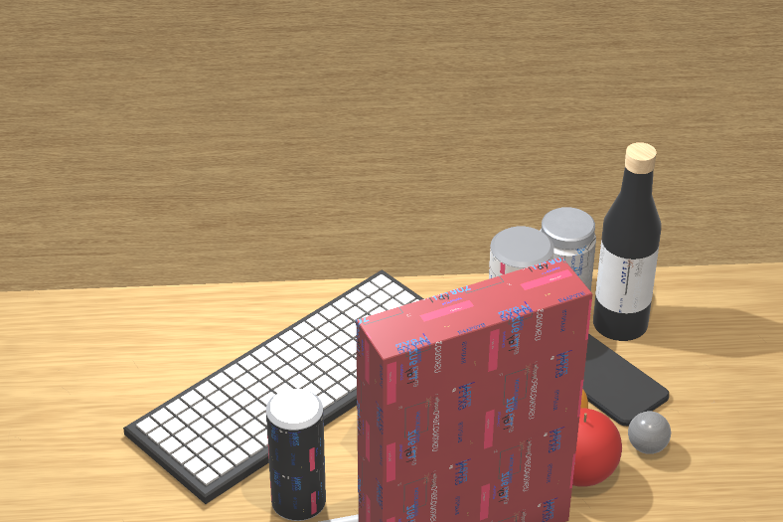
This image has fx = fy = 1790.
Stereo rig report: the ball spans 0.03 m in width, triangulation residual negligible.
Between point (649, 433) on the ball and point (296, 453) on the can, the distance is 0.26 m.
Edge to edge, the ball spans 0.03 m.
